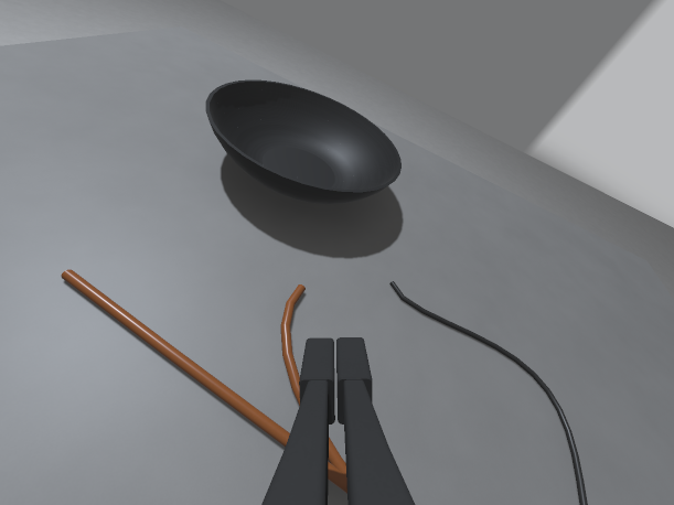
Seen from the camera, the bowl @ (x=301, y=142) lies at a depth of 355 millimetres.
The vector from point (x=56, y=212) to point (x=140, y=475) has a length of 169 millimetres.
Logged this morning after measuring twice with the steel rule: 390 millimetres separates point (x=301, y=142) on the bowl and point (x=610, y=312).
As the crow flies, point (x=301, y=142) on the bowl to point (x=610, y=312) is 390 millimetres.
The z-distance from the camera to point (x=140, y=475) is 130 millimetres.
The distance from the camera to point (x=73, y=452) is 127 millimetres.
